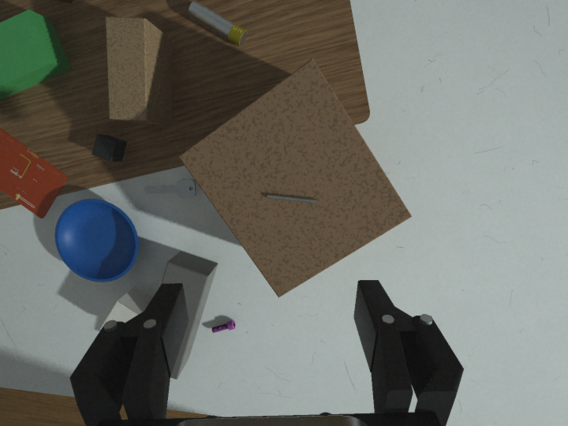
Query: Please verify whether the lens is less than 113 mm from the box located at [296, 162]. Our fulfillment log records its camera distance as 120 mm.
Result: No
